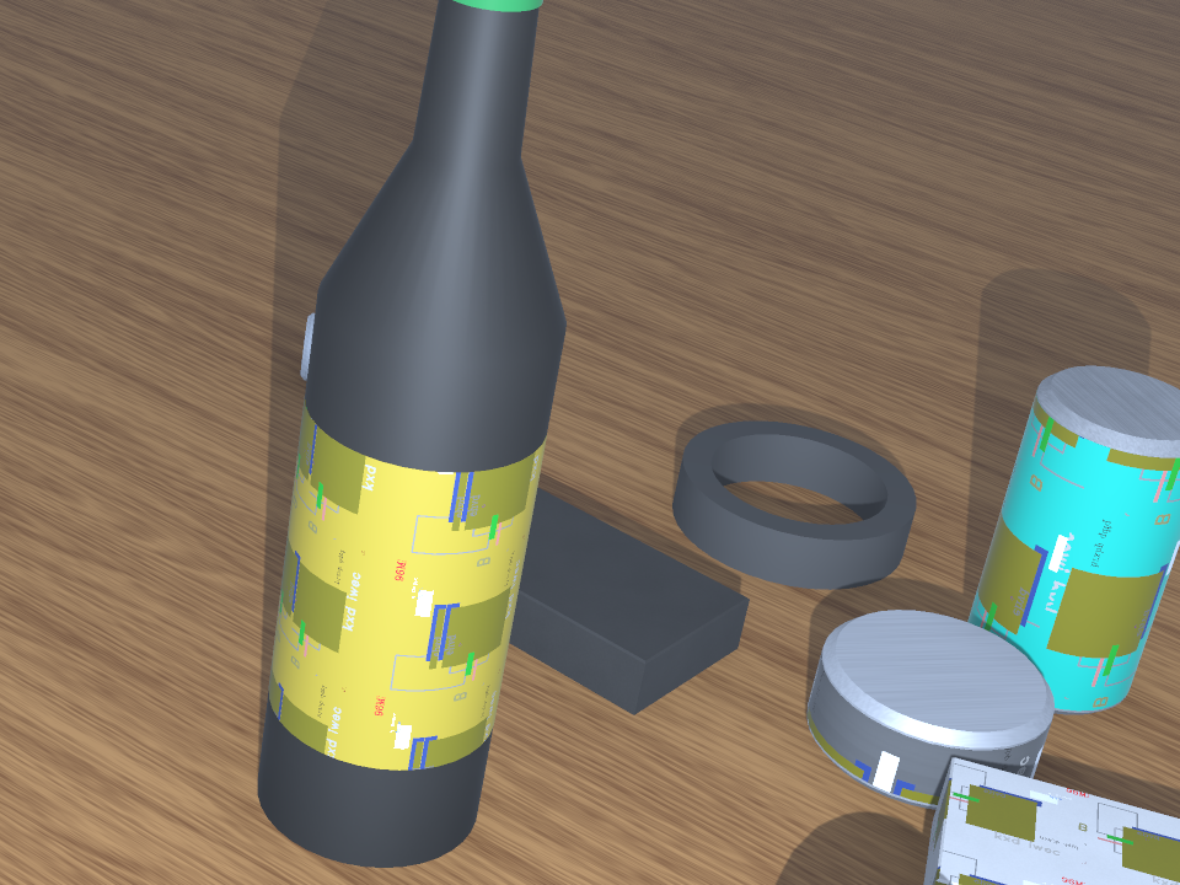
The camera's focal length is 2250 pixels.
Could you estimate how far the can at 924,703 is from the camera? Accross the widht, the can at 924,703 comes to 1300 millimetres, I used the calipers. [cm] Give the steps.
1300 millimetres can't be right, so I'll go by the picture.
Real size: about 8.3 cm
Endpoints: (815, 674), (1043, 746)
Size in pixels = sqrt((1043 - 815)^2 + (746 - 674)^2) = 239 px
Depth = focal length * real size / size in pixels = 2250 * 8.3 / 239 = 78.1 cm
